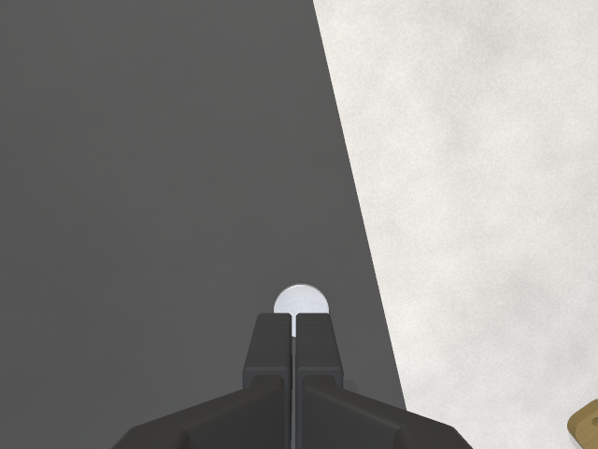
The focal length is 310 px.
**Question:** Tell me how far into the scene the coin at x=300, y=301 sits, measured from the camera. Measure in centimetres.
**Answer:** approx. 11.4 centimeters

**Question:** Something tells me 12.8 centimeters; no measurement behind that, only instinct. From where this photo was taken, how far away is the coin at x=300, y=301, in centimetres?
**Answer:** approx. 11.4 centimeters

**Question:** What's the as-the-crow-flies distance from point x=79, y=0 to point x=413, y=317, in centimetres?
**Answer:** approx. 15.9 centimeters

